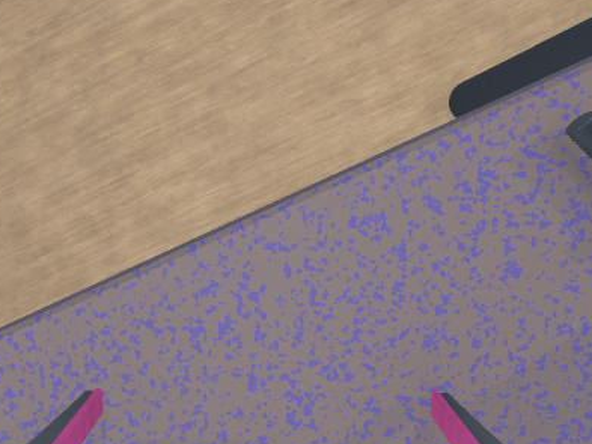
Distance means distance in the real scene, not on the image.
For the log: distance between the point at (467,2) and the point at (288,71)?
41.7cm
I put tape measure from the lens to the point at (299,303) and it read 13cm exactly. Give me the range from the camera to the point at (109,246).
102.7cm
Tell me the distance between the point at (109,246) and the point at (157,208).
15.1cm
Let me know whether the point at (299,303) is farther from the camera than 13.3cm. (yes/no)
no
